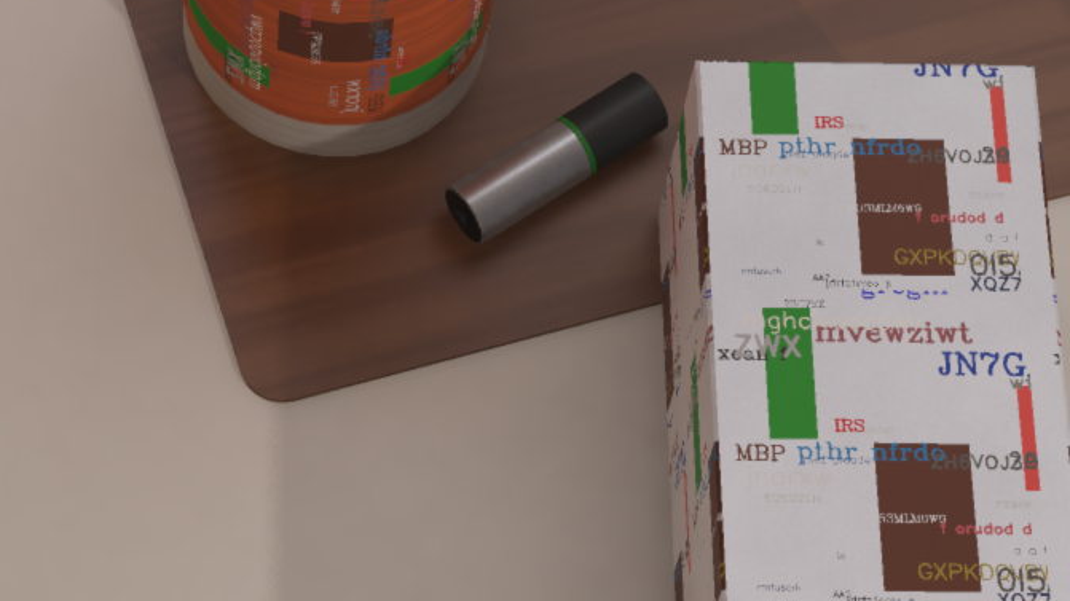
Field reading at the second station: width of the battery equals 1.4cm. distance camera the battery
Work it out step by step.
Actual size = 1.4 cm (your figure)
Edge pixels: (539, 129), (574, 186)
Apparent size = √((574 − 539)² + (186 − 129)²) = 67 px
Focal length ≈ 3850 px
Distance from the camera = focal length × actual size / apparent size = 3850 × 1.4 / 67 = 80.4 cm
